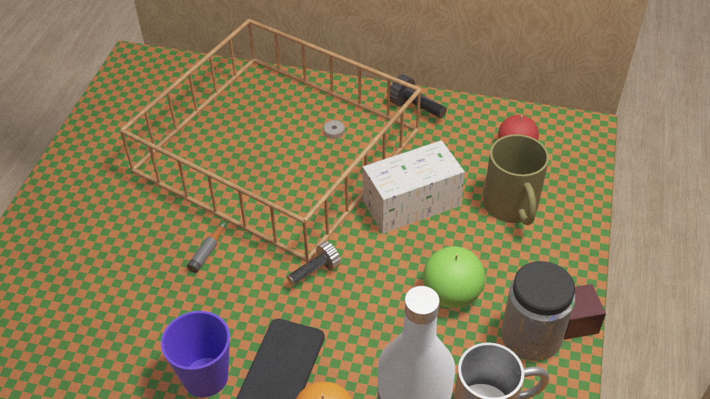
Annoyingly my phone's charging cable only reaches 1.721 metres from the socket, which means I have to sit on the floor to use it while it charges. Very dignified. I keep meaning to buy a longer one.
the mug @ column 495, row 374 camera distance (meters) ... 1.034
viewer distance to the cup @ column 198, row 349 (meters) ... 1.072
